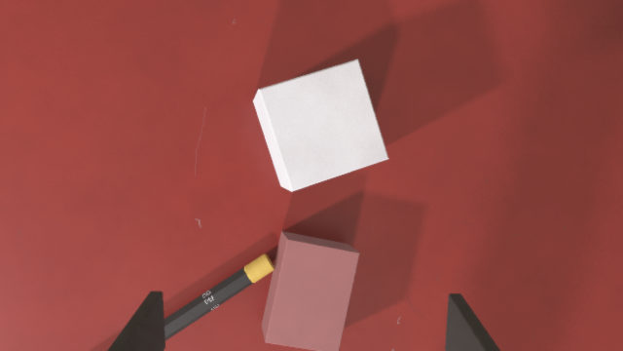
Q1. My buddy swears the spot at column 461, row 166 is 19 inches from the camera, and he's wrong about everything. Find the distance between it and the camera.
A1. 11.5 inches

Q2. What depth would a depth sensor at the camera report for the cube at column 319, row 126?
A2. 9.1 inches

